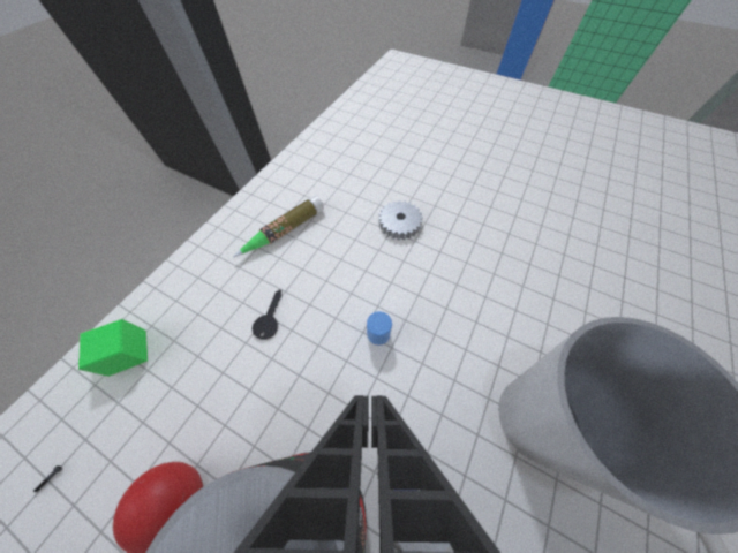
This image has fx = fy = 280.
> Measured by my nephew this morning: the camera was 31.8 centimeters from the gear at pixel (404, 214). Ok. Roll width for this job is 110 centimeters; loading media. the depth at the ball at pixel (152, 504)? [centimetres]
~16.4 cm.
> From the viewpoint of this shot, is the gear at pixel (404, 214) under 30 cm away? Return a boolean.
False
